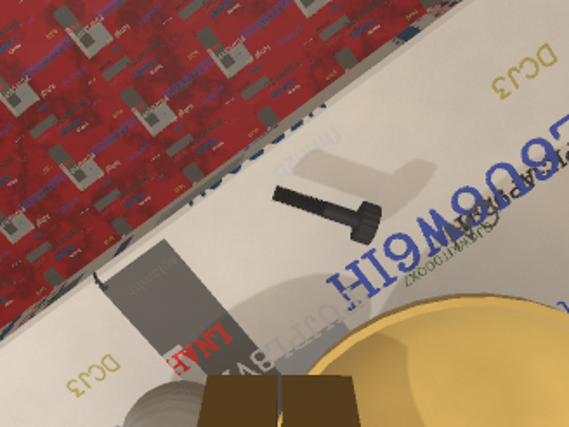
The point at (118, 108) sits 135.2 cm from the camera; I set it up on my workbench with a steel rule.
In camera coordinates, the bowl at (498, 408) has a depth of 33.3 cm.
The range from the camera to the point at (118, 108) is 135.2 cm.
